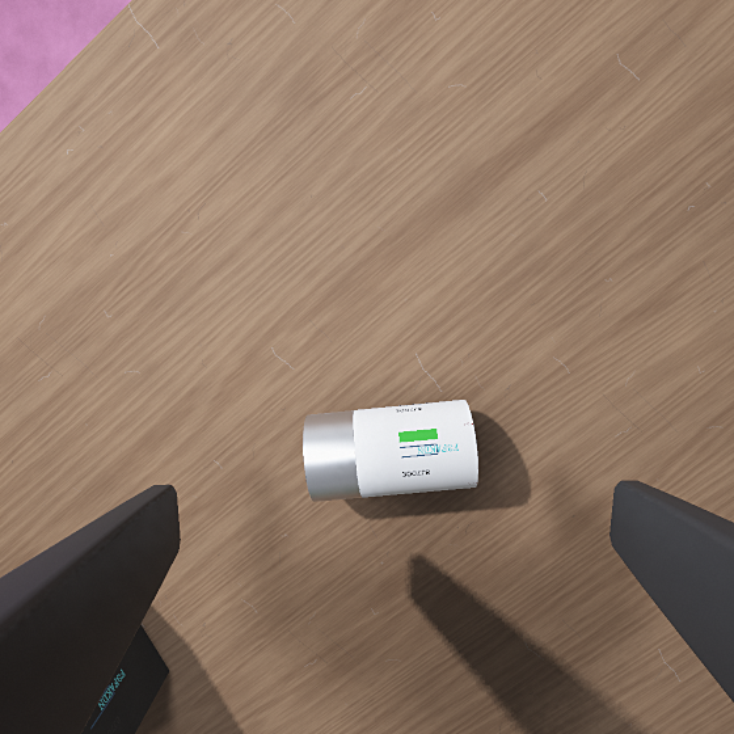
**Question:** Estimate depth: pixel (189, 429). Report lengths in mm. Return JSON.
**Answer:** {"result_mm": 203}

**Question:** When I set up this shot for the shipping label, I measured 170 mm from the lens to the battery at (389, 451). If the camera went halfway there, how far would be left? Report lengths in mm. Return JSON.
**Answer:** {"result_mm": 85}

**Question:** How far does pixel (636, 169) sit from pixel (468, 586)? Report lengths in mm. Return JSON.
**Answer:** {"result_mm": 183}

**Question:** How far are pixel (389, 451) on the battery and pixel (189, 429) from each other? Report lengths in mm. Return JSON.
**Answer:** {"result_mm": 90}

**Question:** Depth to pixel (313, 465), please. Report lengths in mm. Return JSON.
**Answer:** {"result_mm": 171}

